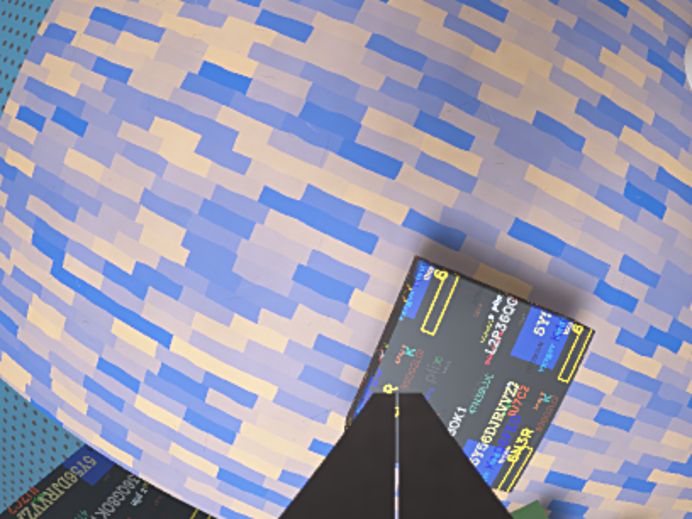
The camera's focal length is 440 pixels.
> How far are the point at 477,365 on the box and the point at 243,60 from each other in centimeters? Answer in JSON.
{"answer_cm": 21.7}
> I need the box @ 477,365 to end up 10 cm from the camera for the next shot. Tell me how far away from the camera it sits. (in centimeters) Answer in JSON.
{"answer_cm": 21.1}
